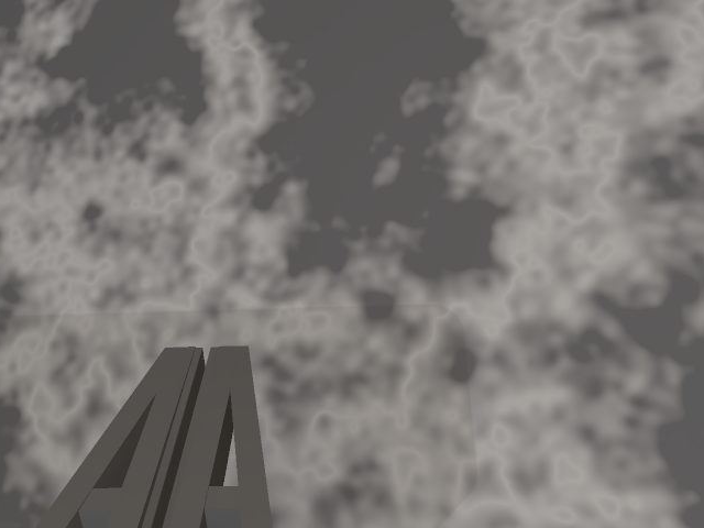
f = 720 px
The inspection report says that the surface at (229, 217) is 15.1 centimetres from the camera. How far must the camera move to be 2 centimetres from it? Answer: 13.1 centimetres
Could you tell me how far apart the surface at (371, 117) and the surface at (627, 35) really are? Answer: ~5.2 centimetres
